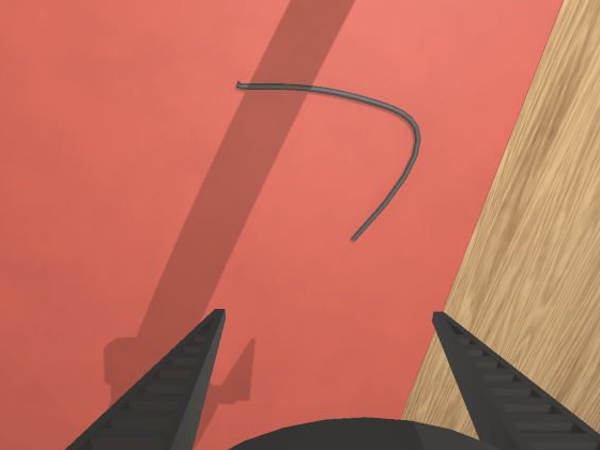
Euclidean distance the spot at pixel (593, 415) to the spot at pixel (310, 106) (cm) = 156.4
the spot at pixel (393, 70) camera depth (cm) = 37.4
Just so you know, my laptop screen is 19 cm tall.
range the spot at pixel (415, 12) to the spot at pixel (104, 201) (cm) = 33.4
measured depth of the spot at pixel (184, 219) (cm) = 42.8
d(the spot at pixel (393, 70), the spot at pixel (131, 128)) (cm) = 24.3
